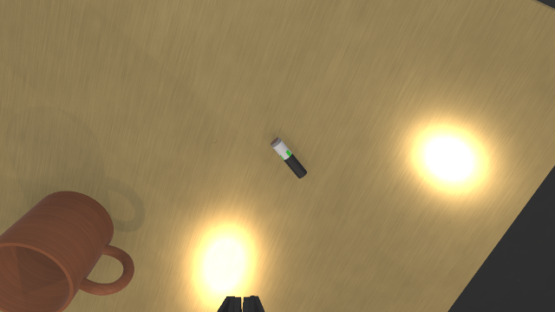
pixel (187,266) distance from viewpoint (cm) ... 40.1
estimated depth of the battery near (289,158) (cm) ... 34.2
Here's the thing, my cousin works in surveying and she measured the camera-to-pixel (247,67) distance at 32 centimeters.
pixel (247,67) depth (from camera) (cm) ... 32
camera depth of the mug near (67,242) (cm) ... 31.1
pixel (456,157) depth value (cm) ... 35.6
